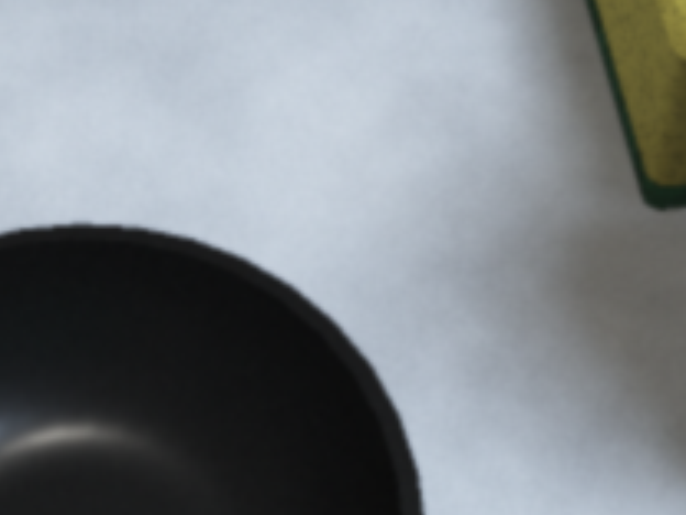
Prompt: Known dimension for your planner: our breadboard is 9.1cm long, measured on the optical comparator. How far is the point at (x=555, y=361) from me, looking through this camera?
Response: It's 26cm away.

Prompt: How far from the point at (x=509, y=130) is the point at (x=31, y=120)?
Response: 8.8cm

